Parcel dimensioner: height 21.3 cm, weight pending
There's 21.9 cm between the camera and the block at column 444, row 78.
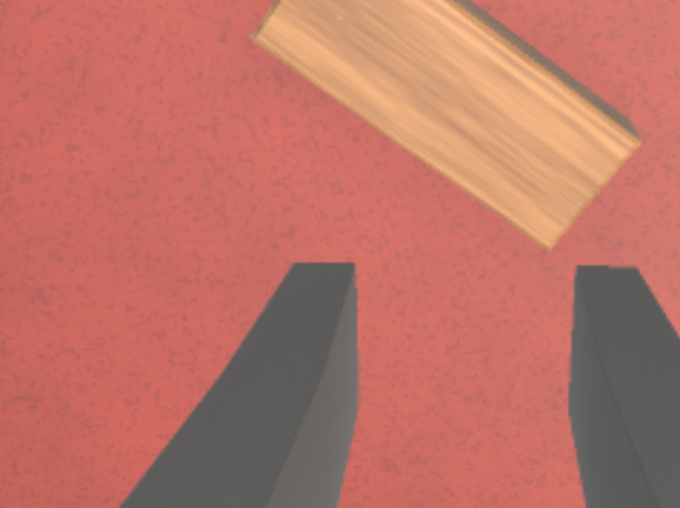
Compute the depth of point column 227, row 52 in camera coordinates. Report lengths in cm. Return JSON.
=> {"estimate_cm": 24.9}
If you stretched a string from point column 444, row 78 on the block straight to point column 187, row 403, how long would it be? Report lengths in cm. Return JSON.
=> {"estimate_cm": 14}
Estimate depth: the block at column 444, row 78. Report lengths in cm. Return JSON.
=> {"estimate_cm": 21.9}
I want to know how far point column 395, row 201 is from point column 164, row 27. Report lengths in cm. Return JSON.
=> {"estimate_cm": 8}
